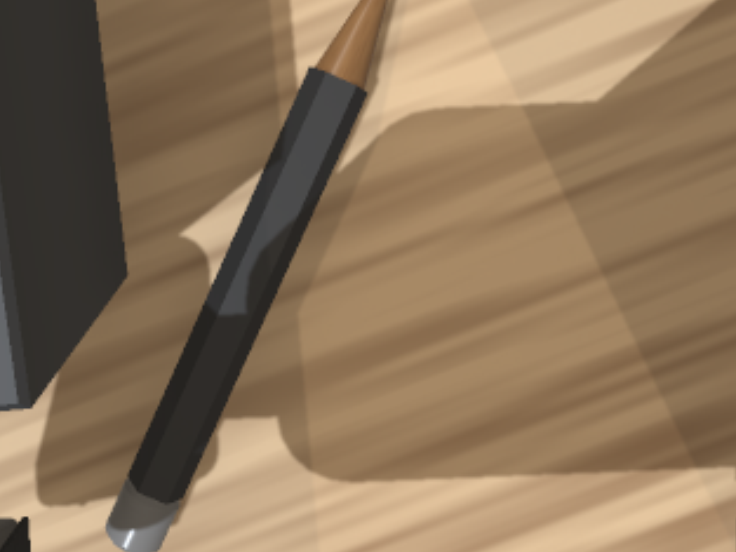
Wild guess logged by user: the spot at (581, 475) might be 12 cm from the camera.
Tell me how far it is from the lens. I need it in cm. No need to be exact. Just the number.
15
